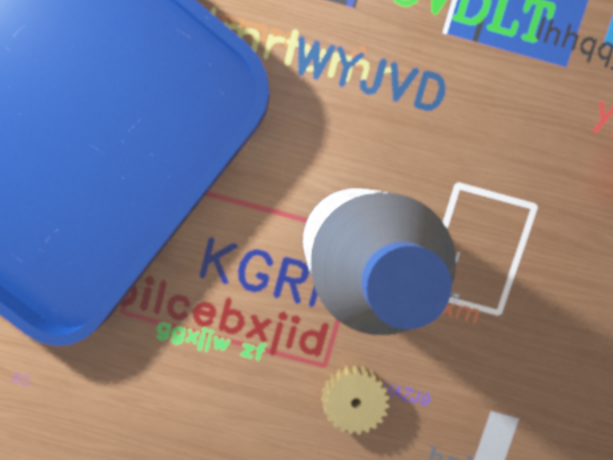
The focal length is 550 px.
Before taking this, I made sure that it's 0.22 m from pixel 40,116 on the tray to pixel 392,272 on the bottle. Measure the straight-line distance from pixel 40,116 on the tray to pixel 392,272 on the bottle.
0.22 m
